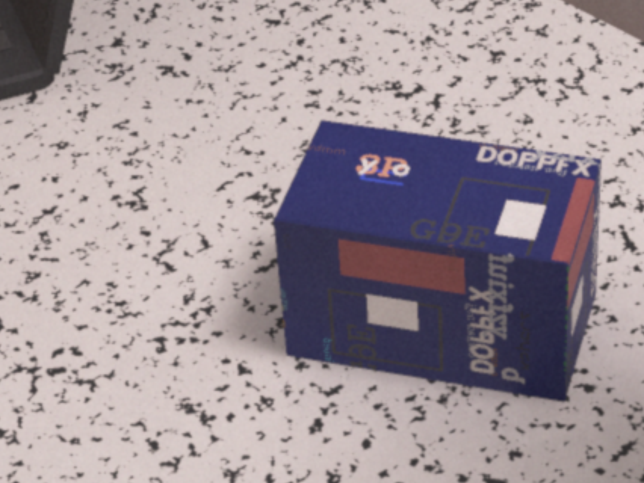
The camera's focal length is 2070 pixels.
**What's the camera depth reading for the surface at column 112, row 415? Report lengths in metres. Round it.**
0.83

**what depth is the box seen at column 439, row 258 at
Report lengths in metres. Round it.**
0.79

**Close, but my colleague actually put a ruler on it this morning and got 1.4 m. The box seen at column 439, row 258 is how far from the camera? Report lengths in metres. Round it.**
1.4

